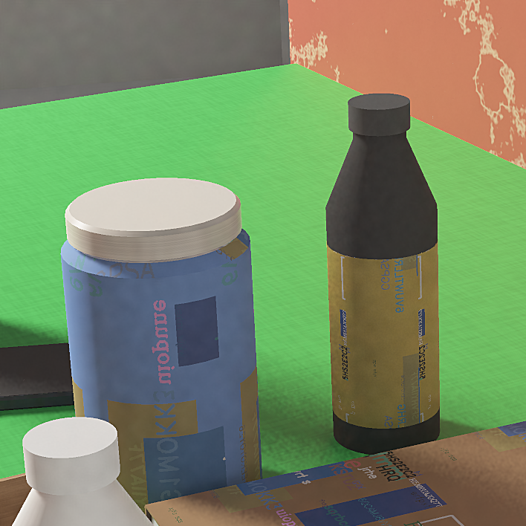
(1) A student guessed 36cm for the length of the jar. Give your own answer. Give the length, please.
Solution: 15cm.
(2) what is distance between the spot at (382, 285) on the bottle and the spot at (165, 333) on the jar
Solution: 12.6cm.
